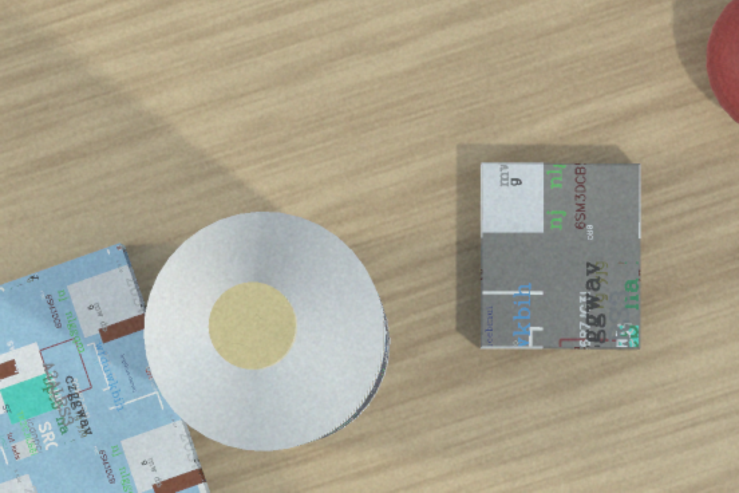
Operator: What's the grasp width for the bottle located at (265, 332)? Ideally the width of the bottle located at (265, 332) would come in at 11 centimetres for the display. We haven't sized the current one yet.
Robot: 8.6 centimetres
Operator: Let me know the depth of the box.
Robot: 139.8 centimetres
